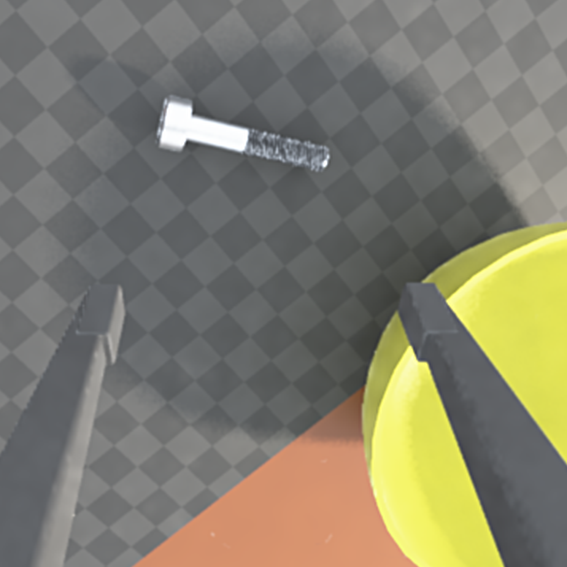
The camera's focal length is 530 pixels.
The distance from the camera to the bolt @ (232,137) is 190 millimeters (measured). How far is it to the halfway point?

95 millimeters

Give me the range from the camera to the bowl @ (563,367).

275 millimeters

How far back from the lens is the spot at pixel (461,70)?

218 millimeters

